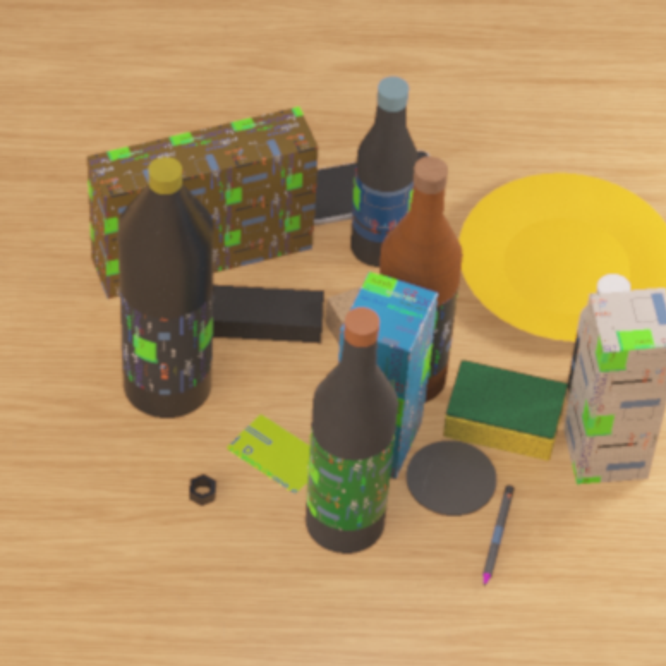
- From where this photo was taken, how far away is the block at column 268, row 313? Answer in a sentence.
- Seen from the camera, the block at column 268, row 313 lies at a depth of 2.56m.
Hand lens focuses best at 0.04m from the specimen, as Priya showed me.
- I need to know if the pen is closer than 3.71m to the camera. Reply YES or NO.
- YES
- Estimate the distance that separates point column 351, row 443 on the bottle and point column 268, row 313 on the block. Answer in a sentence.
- The direct distance between point column 351, row 443 on the bottle and point column 268, row 313 on the block works out to 0.31m.
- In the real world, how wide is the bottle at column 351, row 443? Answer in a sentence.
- The span of the bottle at column 351, row 443 from edge to edge is 0.07m.
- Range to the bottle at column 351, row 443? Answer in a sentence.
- The depth of the bottle at column 351, row 443 is 2.28m.
